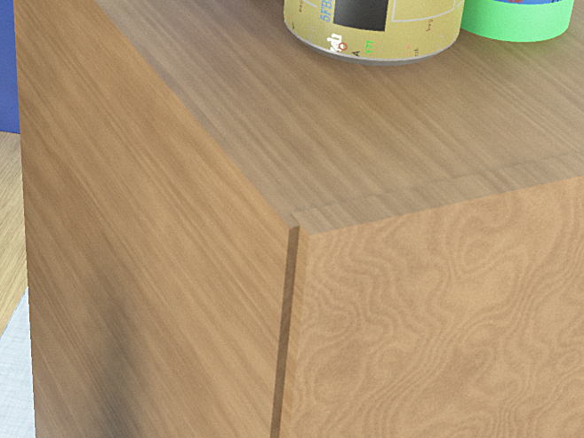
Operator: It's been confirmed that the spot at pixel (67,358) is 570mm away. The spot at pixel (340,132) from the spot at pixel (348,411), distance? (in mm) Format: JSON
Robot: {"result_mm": 80}
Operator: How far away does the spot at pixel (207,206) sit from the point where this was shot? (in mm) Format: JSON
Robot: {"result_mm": 380}
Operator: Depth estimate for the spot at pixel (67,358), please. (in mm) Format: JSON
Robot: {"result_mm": 570}
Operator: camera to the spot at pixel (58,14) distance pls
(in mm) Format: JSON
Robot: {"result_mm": 479}
